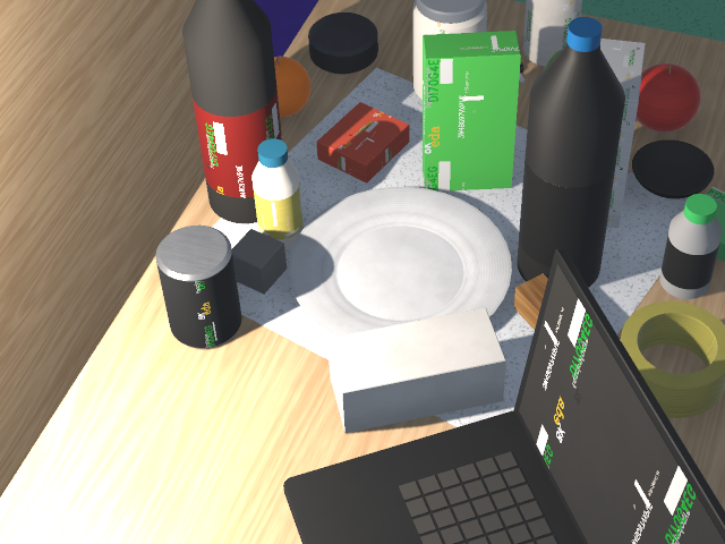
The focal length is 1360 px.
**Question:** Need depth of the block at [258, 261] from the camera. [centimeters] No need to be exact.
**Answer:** 140 cm

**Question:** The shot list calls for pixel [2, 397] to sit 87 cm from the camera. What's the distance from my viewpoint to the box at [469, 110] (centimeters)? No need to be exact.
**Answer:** 144 cm

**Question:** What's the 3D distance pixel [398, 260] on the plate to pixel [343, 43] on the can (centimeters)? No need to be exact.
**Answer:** 34 cm

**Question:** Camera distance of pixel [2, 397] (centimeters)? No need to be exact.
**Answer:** 171 cm

